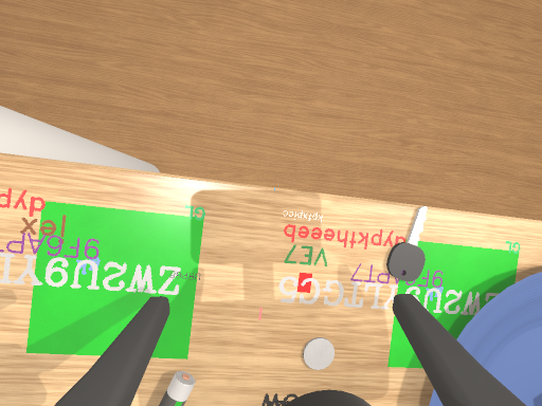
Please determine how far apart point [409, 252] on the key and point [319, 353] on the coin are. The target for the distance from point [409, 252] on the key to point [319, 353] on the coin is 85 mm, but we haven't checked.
about 96 mm
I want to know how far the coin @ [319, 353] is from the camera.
about 230 mm
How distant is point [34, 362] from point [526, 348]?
about 347 mm
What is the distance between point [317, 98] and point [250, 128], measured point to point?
about 240 mm
